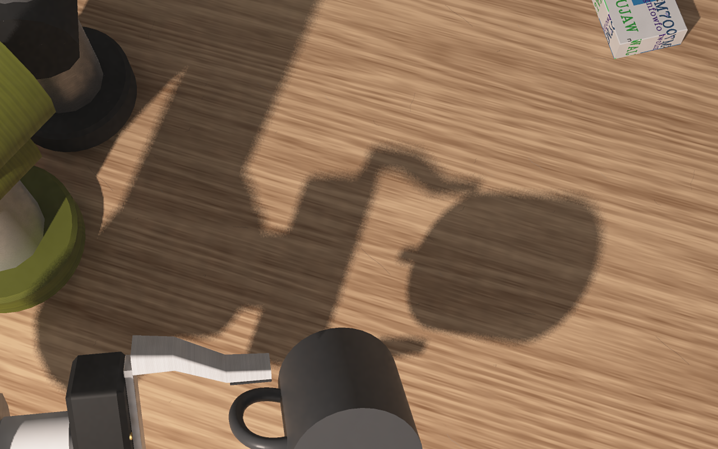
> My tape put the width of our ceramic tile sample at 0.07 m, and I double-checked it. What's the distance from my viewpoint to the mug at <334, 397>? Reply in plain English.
The camera is separated from the mug at <334, 397> by 0.67 m.
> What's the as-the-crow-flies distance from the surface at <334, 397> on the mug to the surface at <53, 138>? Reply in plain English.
A string stretched from the surface at <334, 397> on the mug to the surface at <53, 138> would measure 0.45 m.
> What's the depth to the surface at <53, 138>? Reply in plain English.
The z-distance from the camera to the surface at <53, 138> is 0.98 m.
